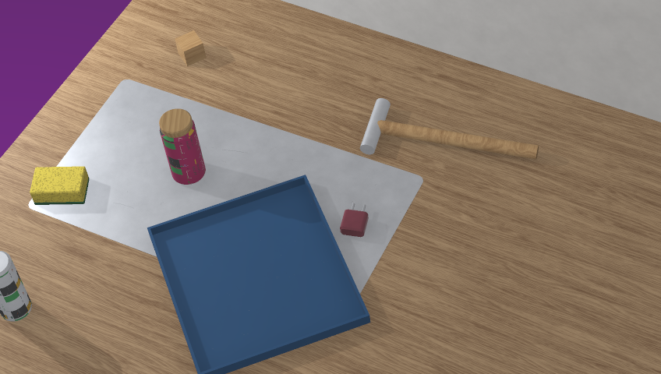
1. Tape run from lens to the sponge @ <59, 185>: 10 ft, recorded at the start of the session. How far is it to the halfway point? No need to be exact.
Going by the figure you gave, it's 5 ft.
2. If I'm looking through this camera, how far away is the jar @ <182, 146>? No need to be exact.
10 ft from the camera.
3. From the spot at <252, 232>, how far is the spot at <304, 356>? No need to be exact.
I get 1 ft.
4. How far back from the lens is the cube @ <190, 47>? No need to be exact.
That's 11 ft.
